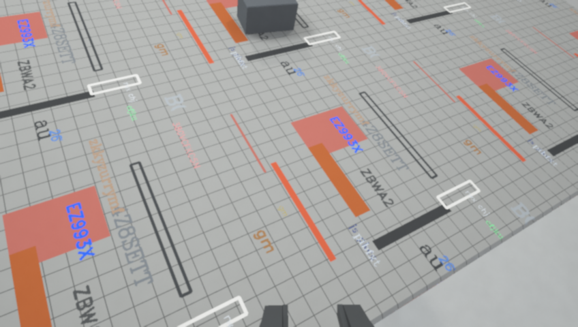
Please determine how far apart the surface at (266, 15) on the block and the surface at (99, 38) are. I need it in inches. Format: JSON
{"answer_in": 4.6}
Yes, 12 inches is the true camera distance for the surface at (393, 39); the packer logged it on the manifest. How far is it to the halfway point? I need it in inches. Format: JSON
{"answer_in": 6}
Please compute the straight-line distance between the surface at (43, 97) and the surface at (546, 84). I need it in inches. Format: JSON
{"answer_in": 14.4}
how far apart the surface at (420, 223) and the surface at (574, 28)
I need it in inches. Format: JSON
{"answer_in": 12.3}
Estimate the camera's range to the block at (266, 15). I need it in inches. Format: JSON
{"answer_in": 10.7}
